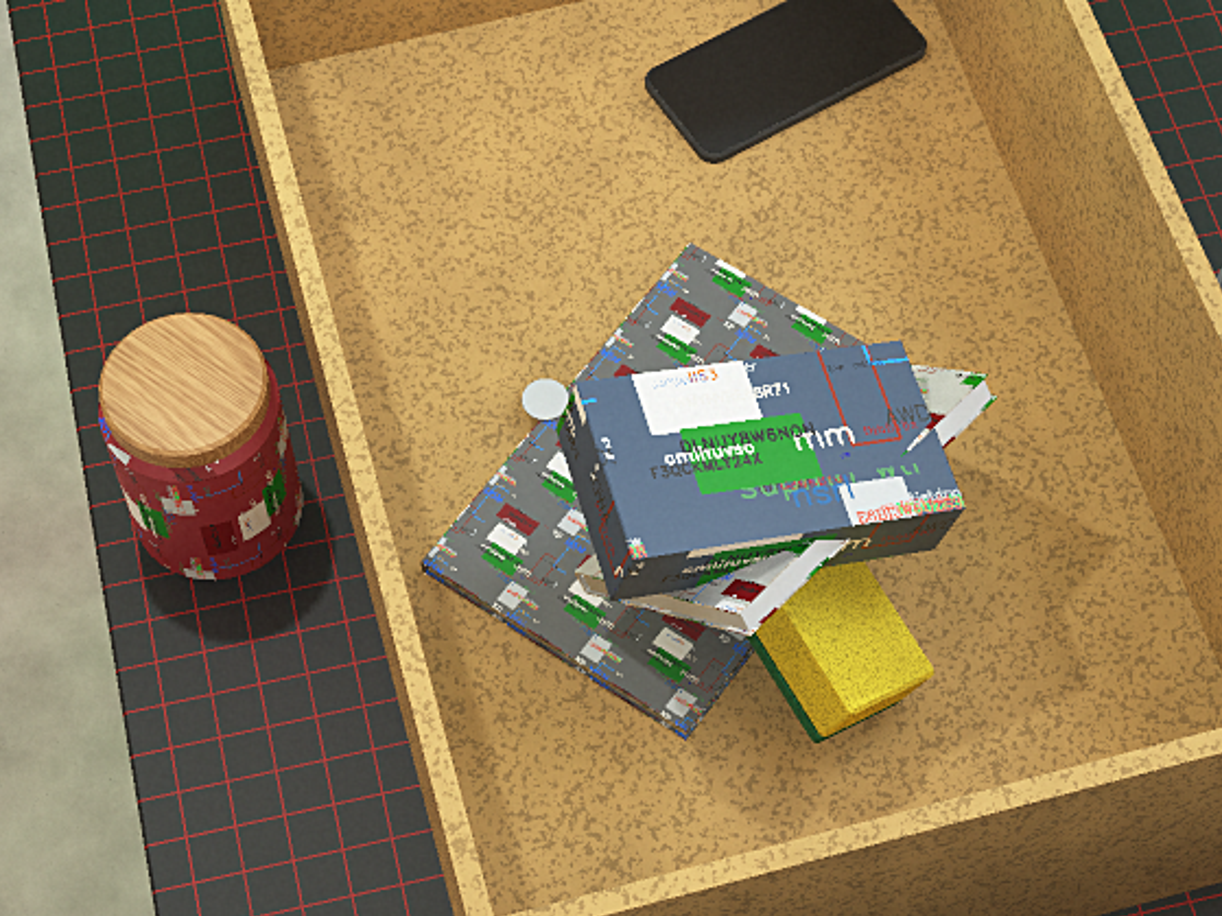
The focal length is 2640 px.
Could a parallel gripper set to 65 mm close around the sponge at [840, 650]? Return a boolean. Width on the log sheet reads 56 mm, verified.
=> true
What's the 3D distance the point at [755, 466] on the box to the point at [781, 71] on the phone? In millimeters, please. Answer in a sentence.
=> I get 288 mm.
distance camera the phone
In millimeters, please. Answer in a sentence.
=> That's 1187 mm.
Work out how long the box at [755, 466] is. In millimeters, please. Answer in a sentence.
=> It's 138 mm long.
